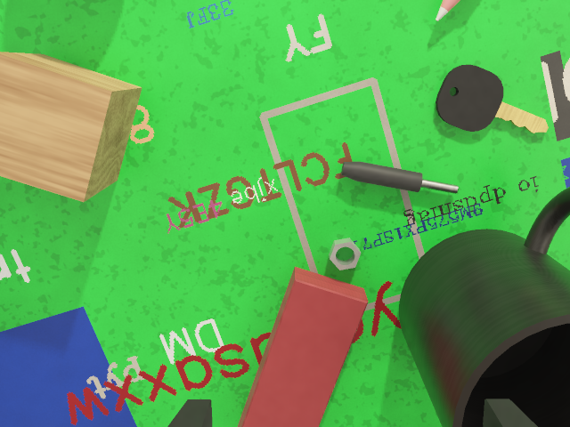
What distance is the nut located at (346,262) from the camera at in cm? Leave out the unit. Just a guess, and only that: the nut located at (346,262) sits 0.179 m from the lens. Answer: 26.7
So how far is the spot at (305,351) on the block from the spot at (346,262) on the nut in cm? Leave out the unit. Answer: 4.6
